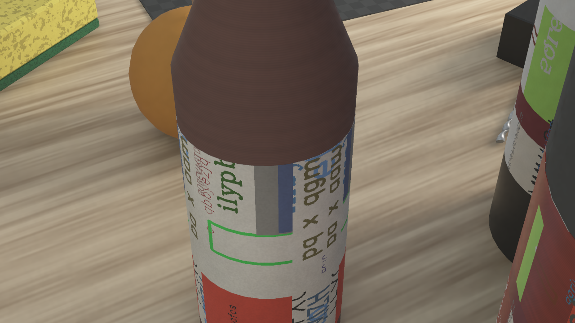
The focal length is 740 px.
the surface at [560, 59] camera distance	26 cm
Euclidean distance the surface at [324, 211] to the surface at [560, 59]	10 cm
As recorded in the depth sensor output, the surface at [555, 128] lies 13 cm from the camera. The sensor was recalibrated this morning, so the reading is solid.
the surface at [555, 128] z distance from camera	13 cm
